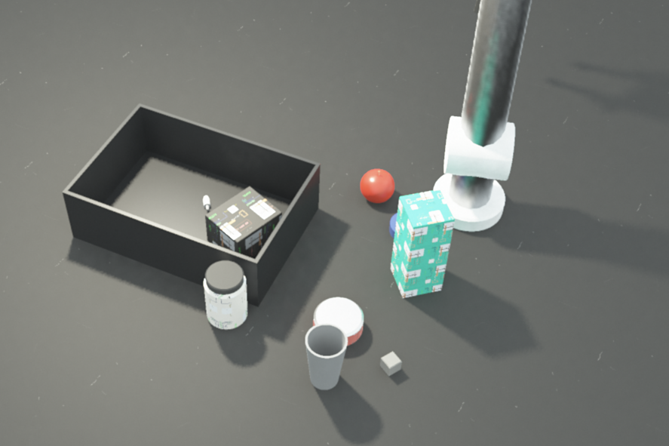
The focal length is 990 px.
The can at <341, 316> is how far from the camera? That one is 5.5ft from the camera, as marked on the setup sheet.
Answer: 5.5ft.
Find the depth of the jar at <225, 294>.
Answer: 5.3ft.
